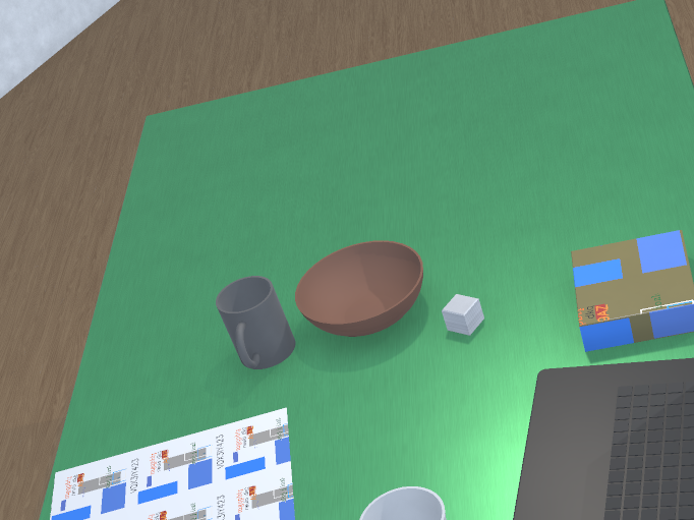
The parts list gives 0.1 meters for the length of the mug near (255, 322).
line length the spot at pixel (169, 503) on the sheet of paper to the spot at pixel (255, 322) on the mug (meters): 0.21
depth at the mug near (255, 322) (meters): 1.46
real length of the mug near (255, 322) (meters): 0.1
